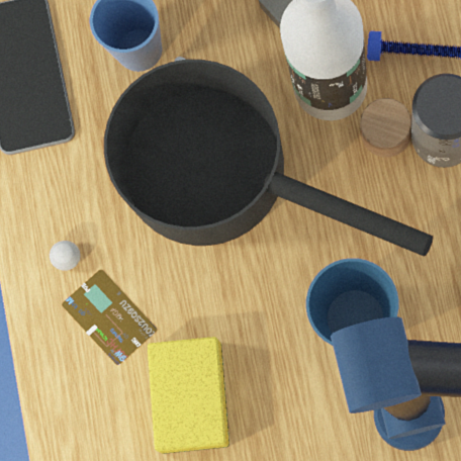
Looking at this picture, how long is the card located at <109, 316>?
0.09 m.
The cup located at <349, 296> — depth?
1.72 m.
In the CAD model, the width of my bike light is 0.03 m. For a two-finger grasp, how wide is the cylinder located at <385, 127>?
0.05 m.
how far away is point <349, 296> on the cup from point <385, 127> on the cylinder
0.17 m.
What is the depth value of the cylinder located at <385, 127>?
1.71 m.
